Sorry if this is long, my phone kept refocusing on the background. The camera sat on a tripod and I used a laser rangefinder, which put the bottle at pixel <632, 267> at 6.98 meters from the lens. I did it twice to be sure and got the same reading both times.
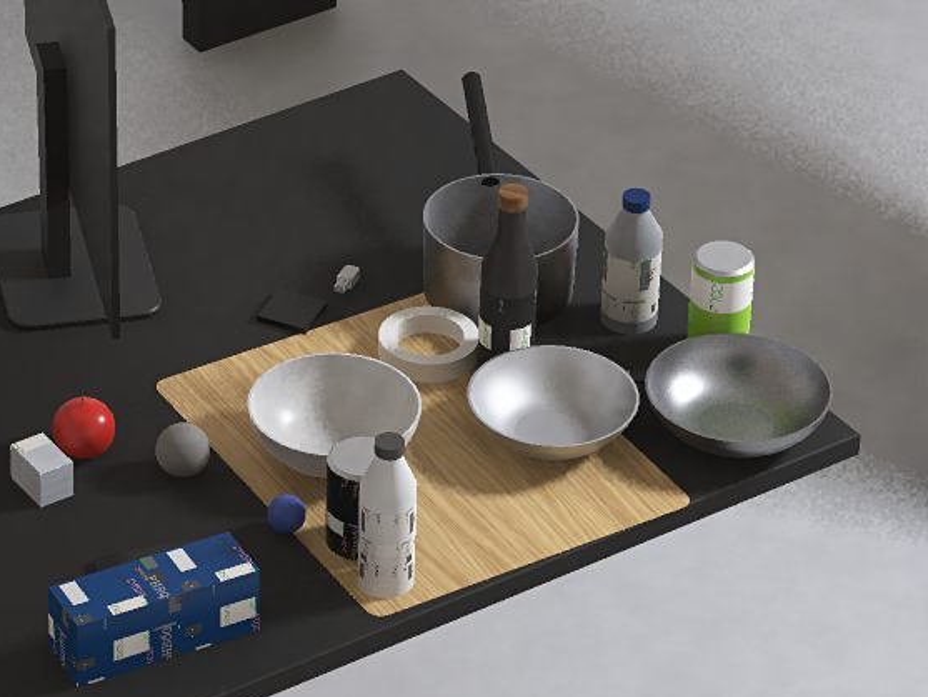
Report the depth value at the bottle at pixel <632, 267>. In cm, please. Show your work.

Distance = 698.0 cm (from the question)
No estimate is needed, so the answer is 698.0 cm.
